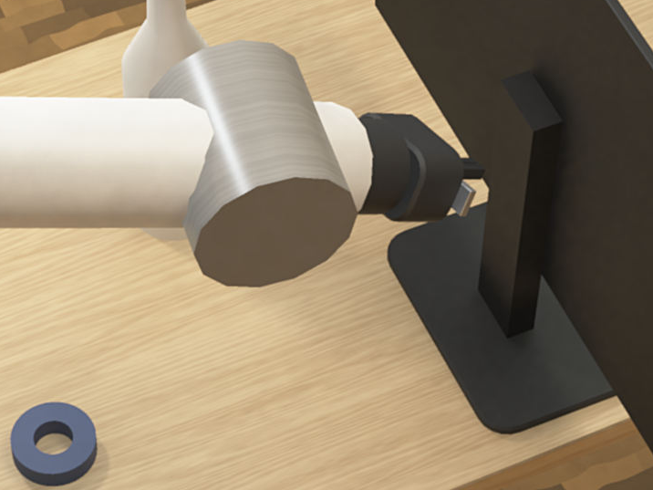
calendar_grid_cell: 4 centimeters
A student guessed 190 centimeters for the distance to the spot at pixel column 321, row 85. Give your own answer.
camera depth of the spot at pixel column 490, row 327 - 226 centimeters
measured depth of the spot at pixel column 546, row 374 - 223 centimeters
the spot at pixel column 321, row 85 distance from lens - 242 centimeters
